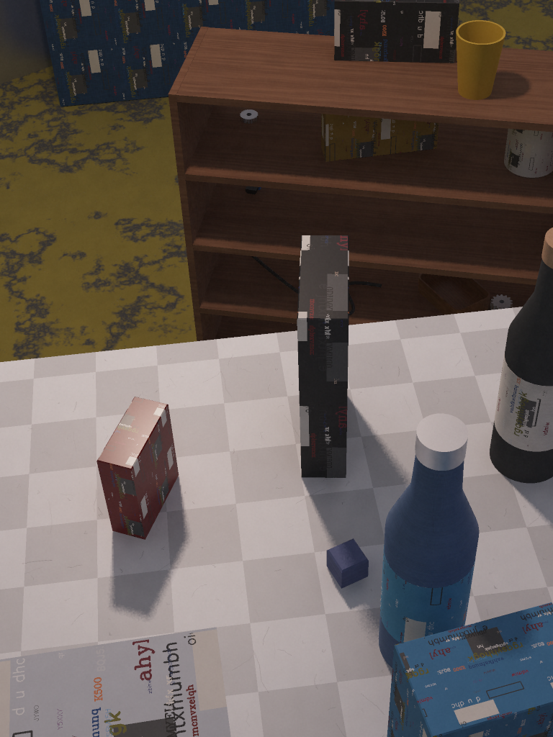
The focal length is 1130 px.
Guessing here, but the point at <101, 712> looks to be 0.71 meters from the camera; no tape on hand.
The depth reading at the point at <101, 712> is 0.79 meters.
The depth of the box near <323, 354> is 0.83 meters.
